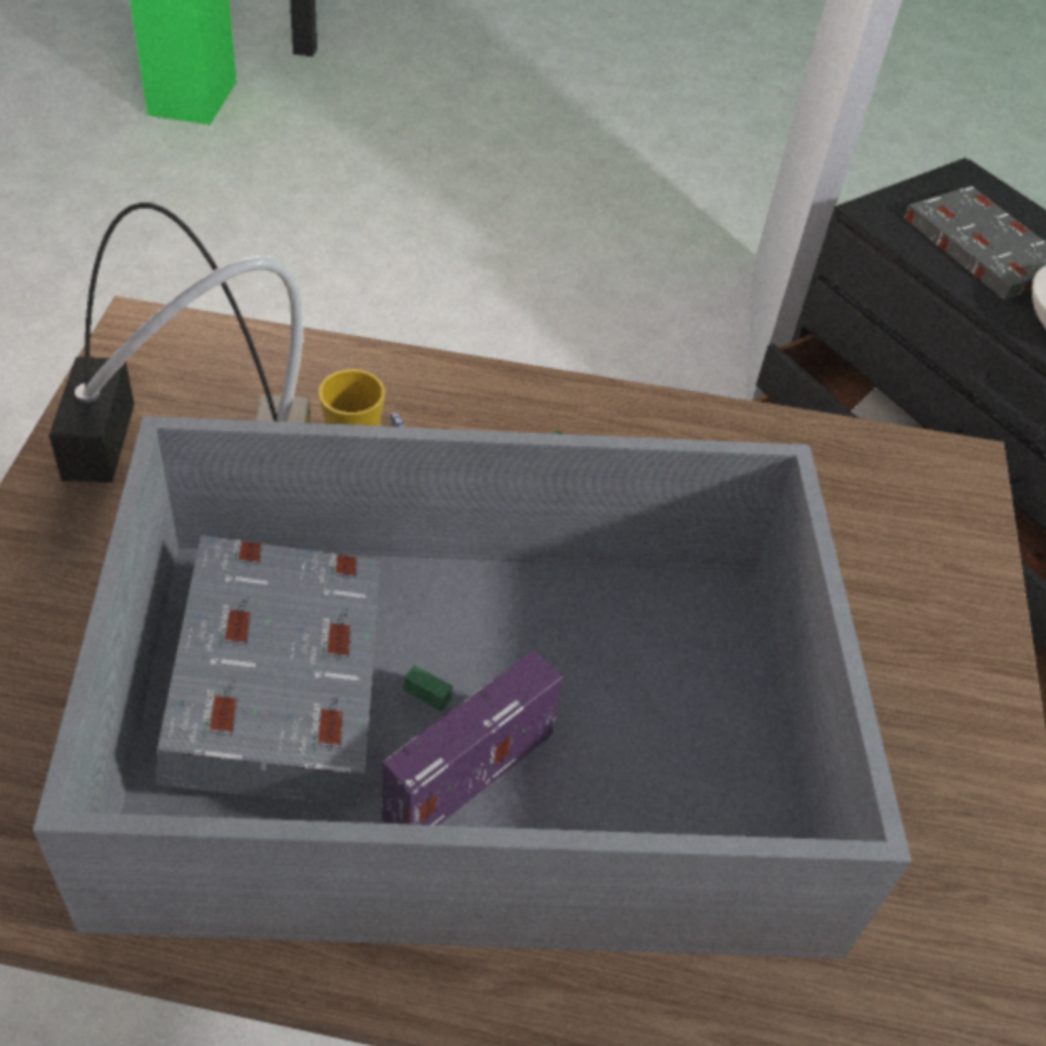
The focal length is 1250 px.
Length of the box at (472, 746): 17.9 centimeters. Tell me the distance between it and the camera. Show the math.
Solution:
Actual size ≈ 17.9 cm (given)
Endpoints: (381, 815), (562, 679)
Apparent size = √((562 - 381)² + (815 - 679)²) = 226 px
Depth = focal length · actual size / apparent size = 1250 · 17.9 / 226 = 99.0 cm
